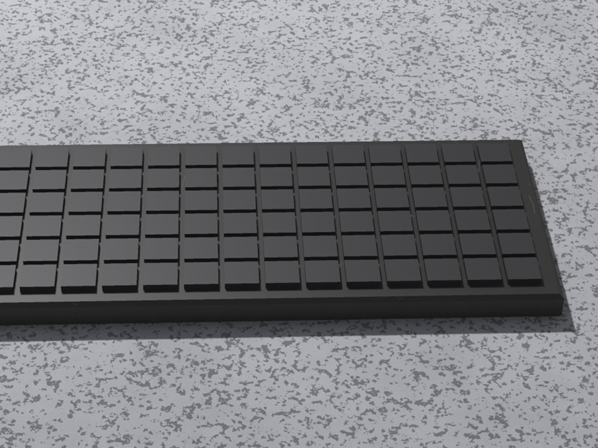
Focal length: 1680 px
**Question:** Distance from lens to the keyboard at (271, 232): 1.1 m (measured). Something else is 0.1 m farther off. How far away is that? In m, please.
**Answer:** 1.2 m.

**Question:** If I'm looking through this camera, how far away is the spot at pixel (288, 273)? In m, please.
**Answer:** 1.067 m.

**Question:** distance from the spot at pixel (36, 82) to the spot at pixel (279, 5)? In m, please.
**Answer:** 0.221 m.

